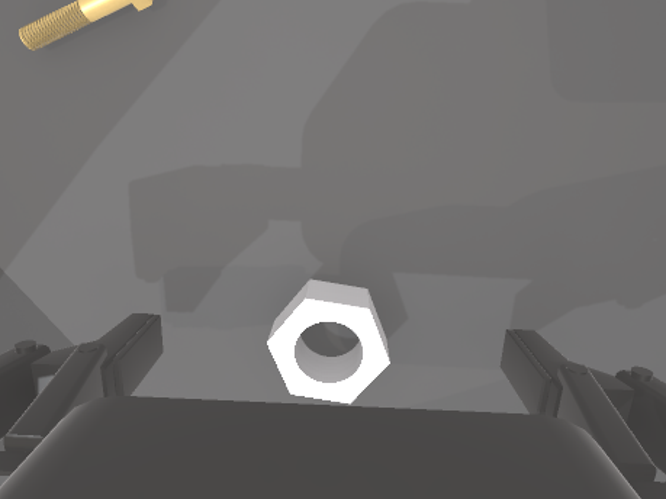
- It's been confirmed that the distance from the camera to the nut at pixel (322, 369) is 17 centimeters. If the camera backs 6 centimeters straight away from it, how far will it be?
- 23 centimeters
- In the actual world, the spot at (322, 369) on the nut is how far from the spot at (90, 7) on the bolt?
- 12.8 centimeters
